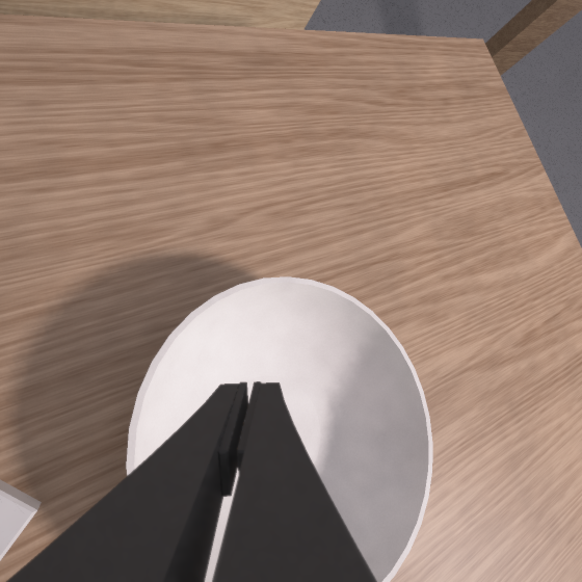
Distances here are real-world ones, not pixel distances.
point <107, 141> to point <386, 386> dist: 8.7 inches
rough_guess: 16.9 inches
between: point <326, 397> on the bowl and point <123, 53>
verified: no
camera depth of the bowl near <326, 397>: 10.4 inches
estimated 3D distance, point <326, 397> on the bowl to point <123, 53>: 10 inches
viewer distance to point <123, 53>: 10.6 inches
